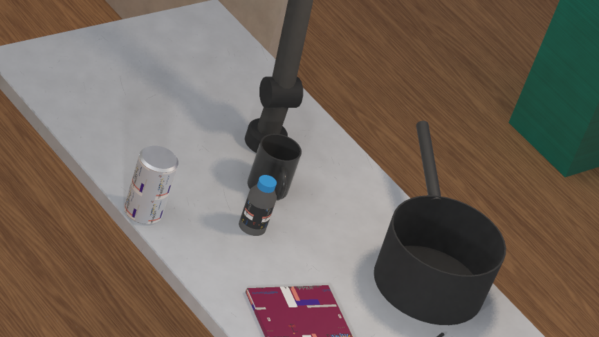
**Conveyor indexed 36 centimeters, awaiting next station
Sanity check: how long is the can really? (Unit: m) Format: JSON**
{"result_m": 0.13}

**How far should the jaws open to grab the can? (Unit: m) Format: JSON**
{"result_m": 0.06}

